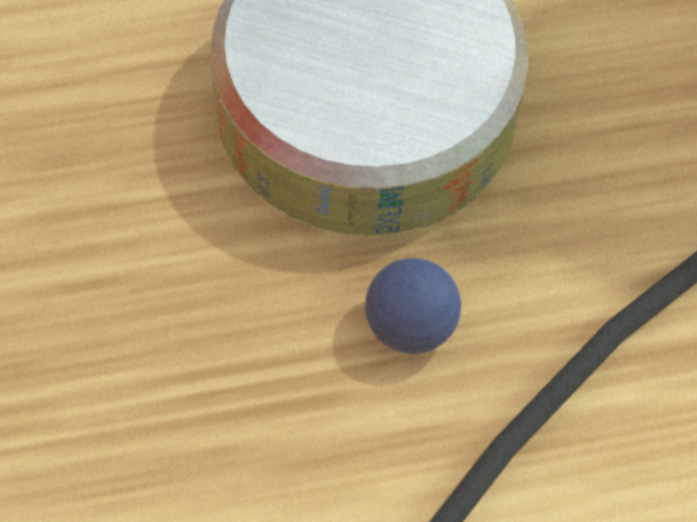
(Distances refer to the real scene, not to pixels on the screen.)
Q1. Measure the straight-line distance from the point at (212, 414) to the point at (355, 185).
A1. Approximately 7 cm

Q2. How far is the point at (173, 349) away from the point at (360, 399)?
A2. Approximately 5.1 cm

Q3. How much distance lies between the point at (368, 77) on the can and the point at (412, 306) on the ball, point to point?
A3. Approximately 6.3 cm

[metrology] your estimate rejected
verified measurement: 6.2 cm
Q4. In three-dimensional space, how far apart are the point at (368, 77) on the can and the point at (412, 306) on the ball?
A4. 6.2 cm

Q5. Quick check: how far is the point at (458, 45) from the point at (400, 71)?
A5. Approximately 1.8 cm

